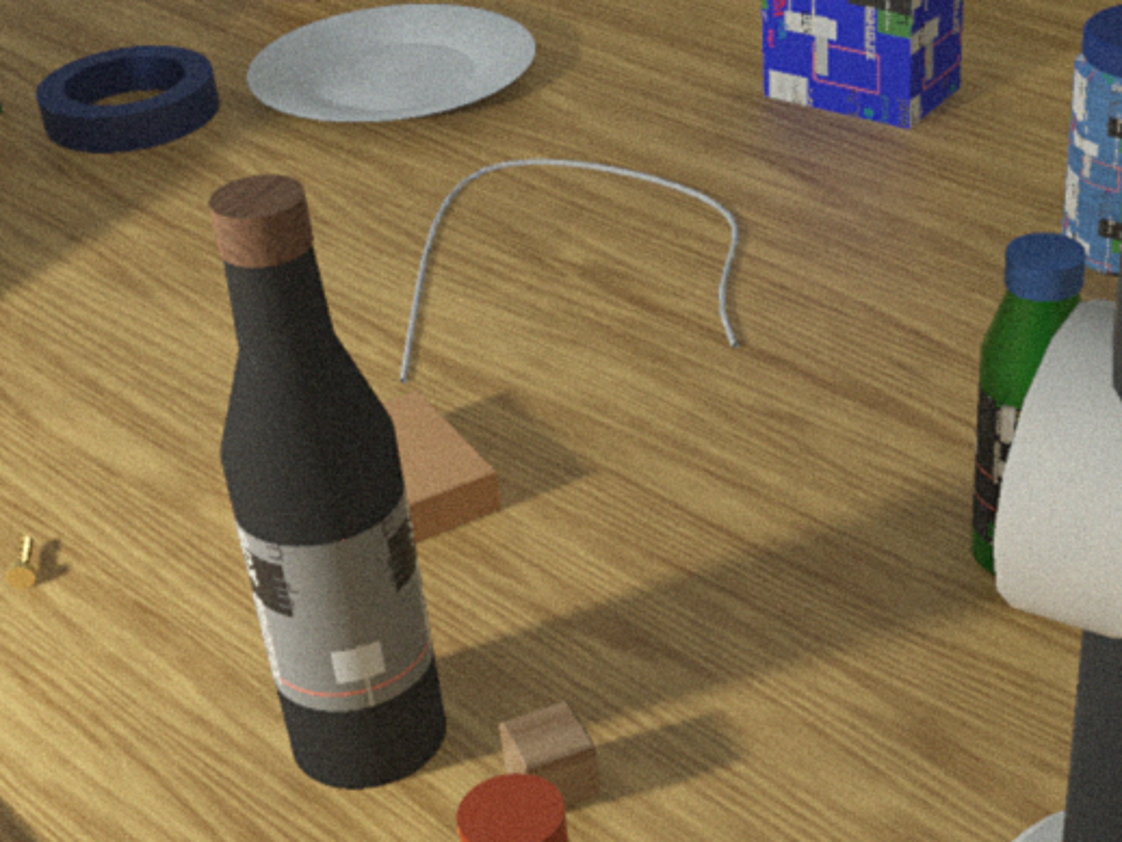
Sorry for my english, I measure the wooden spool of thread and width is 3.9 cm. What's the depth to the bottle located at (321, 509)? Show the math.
Actual size ≈ 5.8 cm
Endpoints: (230, 501), (399, 461)
Apparent size = √((399 − 230)² + (501 − 461)²) = 174 px
Focal length ≈ 1880 px
Depth = focal length × actual size ÷ apparent size = 1880 × 5.8 ÷ 174 = 62.7 cm
